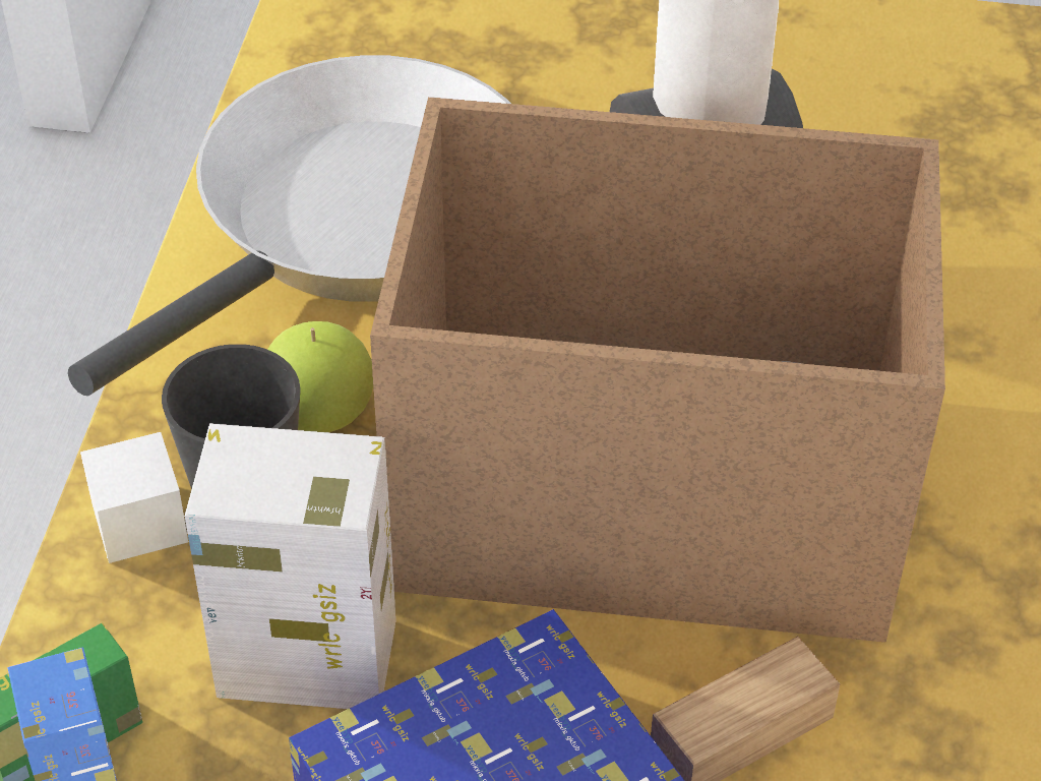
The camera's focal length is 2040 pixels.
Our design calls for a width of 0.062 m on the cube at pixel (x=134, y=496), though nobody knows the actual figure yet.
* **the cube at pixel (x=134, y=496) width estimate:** 0.051 m
